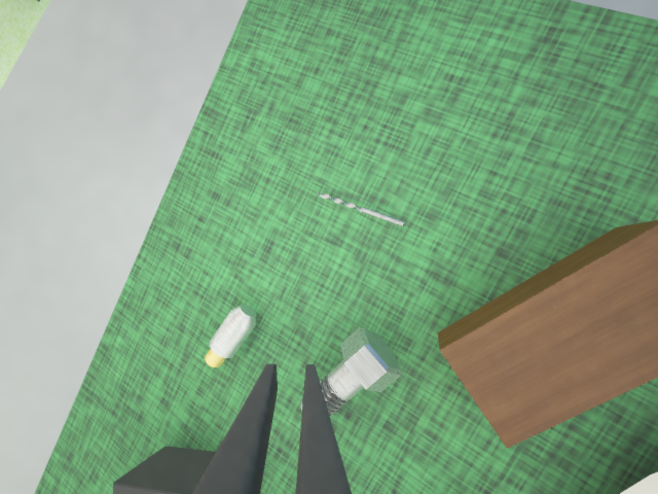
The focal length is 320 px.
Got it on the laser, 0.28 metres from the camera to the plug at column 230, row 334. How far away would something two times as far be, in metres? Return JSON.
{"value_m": 0.56}
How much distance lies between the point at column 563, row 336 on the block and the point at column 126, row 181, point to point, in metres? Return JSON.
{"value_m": 0.419}
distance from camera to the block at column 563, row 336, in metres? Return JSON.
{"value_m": 0.184}
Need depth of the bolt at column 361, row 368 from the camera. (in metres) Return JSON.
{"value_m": 0.23}
